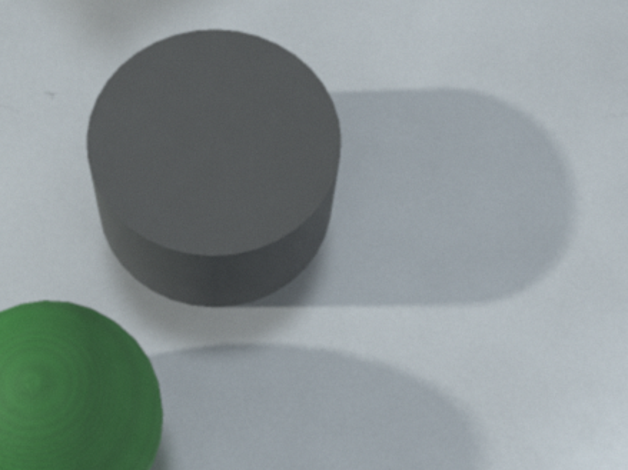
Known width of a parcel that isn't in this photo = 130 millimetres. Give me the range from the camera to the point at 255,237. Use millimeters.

248 millimetres.

